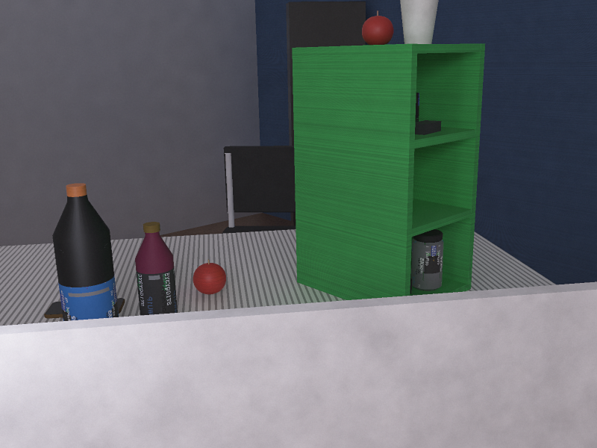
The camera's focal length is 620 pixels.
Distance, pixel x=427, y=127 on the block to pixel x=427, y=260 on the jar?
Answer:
About 28 centimeters.
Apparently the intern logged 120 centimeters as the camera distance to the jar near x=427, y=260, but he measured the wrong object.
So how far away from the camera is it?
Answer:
About 128.2 centimeters.
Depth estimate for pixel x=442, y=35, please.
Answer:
About 349.1 centimeters.
